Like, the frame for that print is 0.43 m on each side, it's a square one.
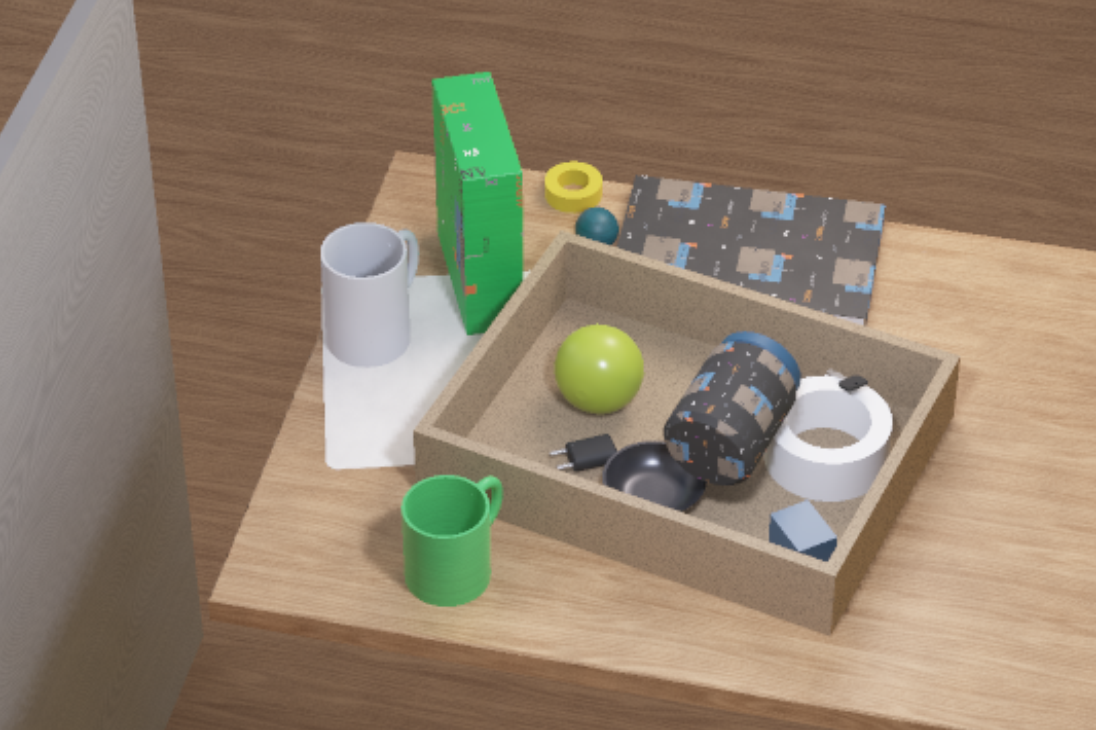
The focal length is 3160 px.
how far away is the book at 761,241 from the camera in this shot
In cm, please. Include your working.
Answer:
True size ~ 24.7 cm
Edges: (623, 222), (875, 264)
Size in pixels = sqrt((875 - 623)**2 + (264 - 222)**2) = 255 px
Distance from the camera = focal length * true size / size in pixels = 3160 * 24.7 / 255 = 306.1 cm
